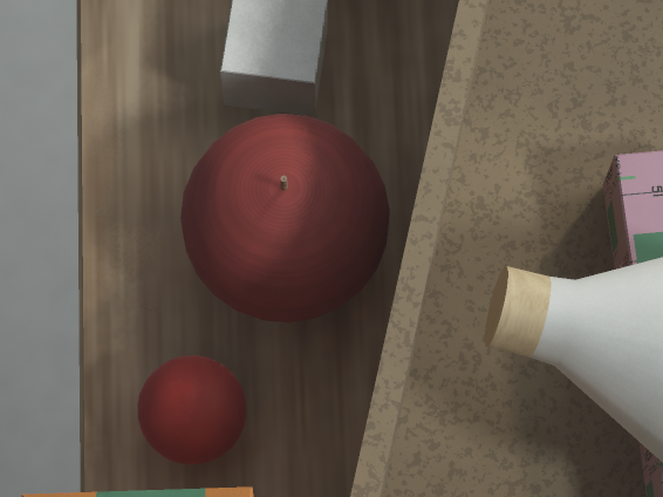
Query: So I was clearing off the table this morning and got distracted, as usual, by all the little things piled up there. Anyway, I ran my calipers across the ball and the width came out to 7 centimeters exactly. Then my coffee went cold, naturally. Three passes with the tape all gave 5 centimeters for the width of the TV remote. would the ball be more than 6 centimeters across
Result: Yes.
